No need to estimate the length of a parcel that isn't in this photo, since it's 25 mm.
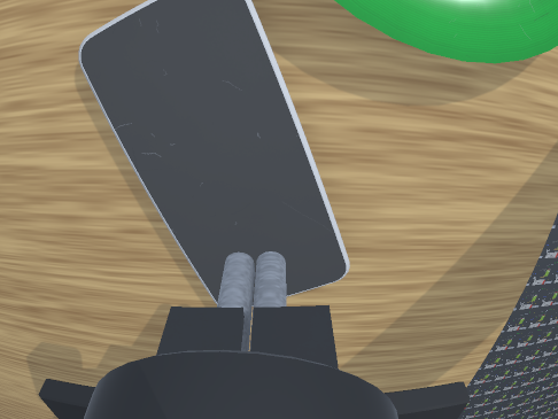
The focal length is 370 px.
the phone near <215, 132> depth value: 137 mm
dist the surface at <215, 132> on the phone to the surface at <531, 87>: 144 mm
